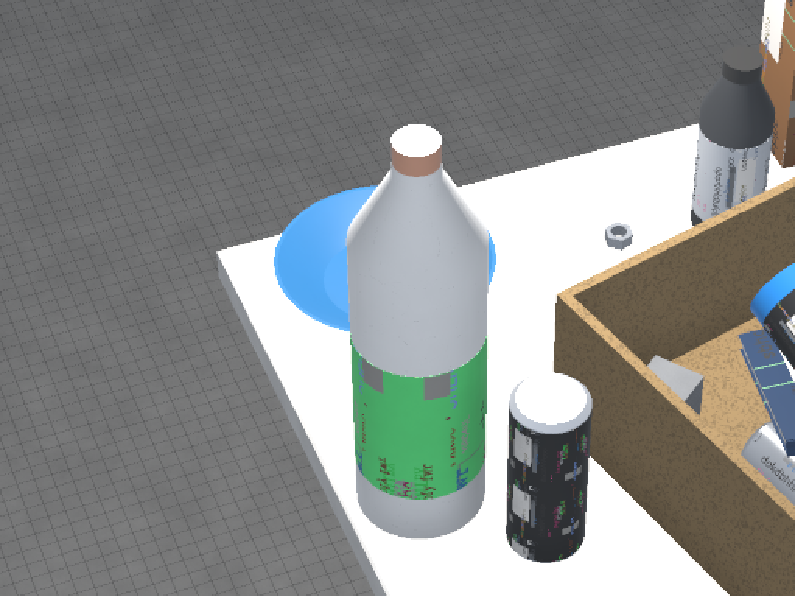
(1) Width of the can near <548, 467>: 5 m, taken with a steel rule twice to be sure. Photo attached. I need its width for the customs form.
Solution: I think there's been a mix-up: it looks like 5 cm, not 5 m.
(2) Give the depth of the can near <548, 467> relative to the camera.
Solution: 149 cm
